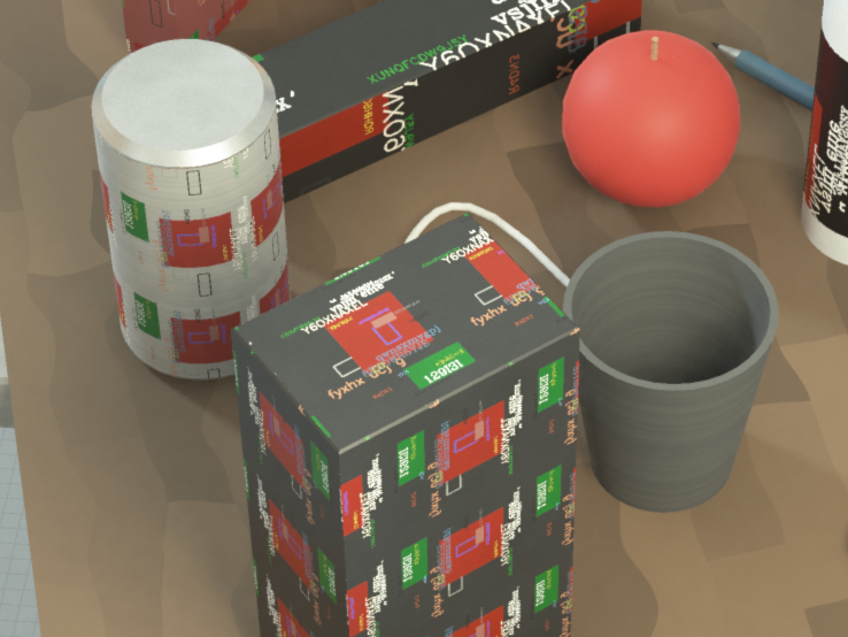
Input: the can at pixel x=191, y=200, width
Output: 6.5 centimeters
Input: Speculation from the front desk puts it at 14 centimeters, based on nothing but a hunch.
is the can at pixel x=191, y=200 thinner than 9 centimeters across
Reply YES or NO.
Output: YES
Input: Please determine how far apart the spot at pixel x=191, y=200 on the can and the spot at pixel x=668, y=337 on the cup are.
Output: 18.5 centimeters
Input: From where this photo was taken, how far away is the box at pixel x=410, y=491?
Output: 97.4 centimeters
